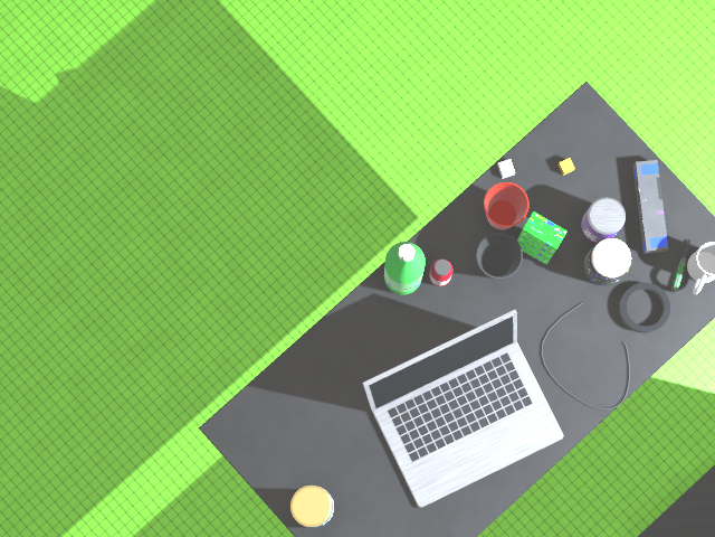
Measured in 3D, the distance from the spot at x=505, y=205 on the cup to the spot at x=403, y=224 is 0.91 metres.
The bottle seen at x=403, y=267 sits 3.42 metres from the camera.
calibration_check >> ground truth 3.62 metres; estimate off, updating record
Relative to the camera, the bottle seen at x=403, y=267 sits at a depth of 3.62 metres.
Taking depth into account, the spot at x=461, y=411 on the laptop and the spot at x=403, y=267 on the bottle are 0.37 metres apart.
